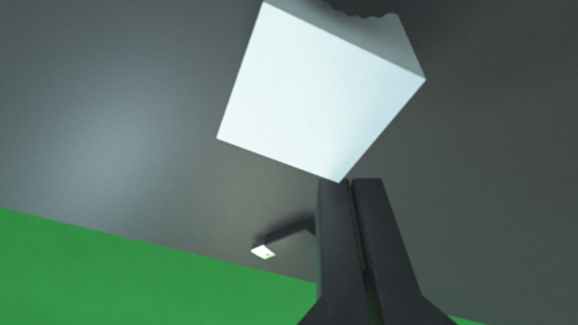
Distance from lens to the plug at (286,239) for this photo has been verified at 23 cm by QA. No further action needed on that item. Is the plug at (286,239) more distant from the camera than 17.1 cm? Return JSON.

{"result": true}

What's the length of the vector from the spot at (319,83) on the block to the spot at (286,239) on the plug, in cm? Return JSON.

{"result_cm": 15.8}

